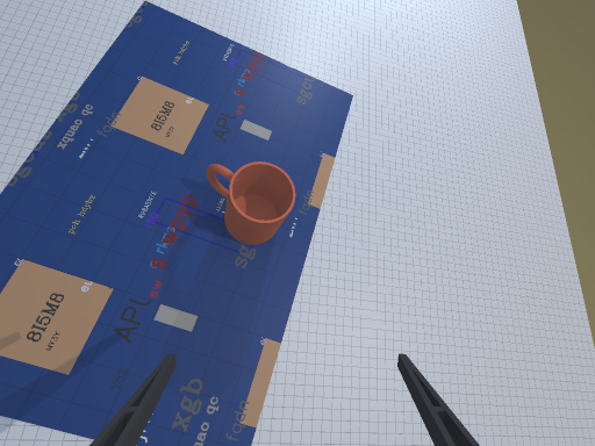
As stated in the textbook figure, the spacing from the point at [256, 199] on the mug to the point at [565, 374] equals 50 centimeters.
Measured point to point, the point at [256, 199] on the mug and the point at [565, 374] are 50 centimeters apart.
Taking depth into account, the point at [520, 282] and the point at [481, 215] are 11.4 centimeters apart.
